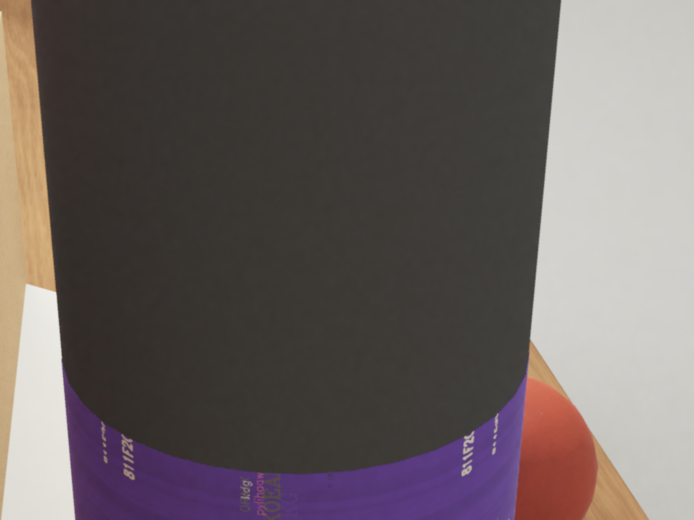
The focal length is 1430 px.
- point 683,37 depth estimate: 3079 millimetres.
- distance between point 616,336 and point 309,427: 1763 millimetres.
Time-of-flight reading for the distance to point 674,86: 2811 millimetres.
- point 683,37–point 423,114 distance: 2993 millimetres.
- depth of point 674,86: 2811 millimetres.
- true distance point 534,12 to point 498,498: 93 millimetres.
